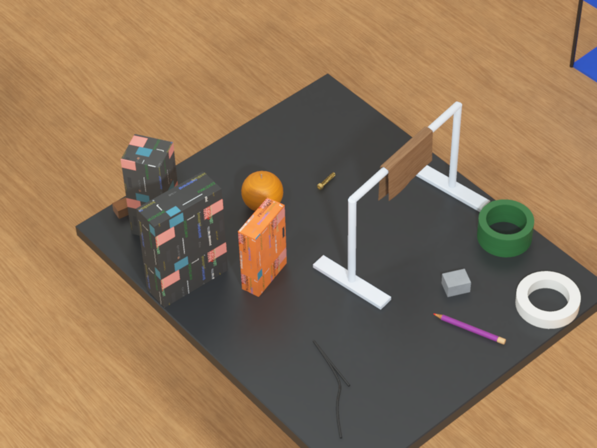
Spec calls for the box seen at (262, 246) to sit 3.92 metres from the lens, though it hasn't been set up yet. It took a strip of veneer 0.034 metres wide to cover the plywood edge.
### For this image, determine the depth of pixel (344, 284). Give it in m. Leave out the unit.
2.94

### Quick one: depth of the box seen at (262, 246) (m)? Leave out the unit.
2.85

